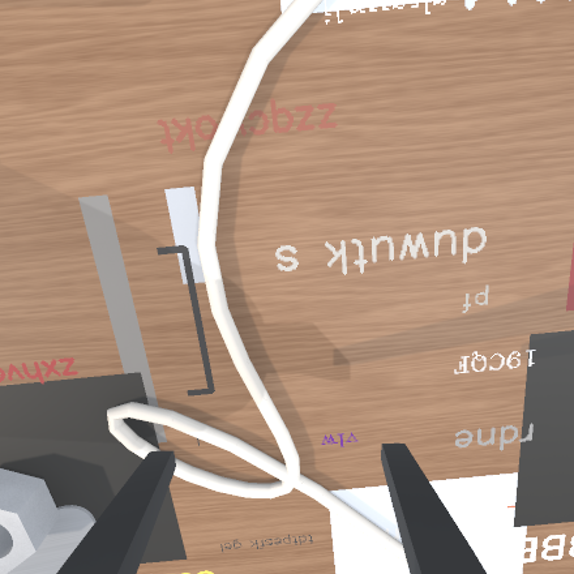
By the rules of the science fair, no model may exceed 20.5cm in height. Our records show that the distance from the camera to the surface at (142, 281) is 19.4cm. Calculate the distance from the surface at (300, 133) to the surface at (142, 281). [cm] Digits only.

9.6

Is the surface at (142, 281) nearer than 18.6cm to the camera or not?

No.

